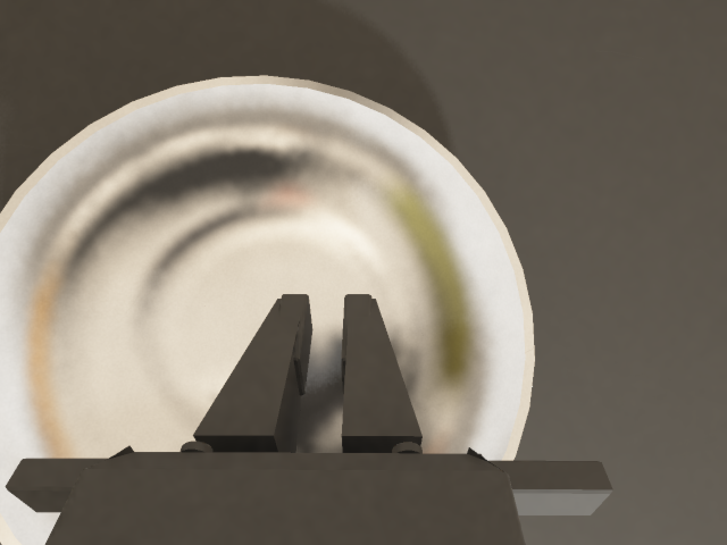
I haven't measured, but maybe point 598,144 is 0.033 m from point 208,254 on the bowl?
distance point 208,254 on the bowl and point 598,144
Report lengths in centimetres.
Straight-line distance, point 208,254 on the bowl to point 598,144: 17.7 cm.
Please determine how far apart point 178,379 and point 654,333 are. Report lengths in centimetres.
The vector from point 178,379 to point 654,333 has a length of 18.9 cm.
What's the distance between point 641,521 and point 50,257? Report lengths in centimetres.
The direct distance between point 641,521 and point 50,257 works out to 22.6 cm.
